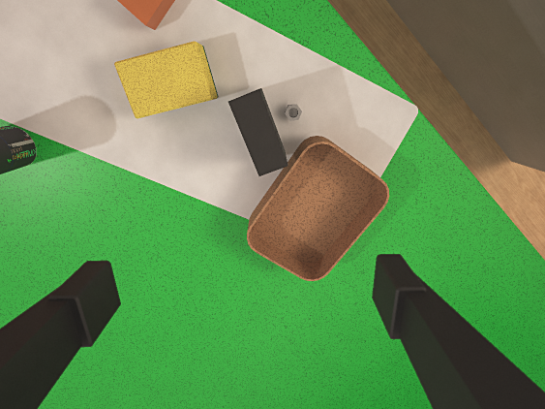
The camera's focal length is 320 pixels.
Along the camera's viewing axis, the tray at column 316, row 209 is 46 cm out.
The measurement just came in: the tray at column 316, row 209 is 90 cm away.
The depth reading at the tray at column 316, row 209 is 90 cm.
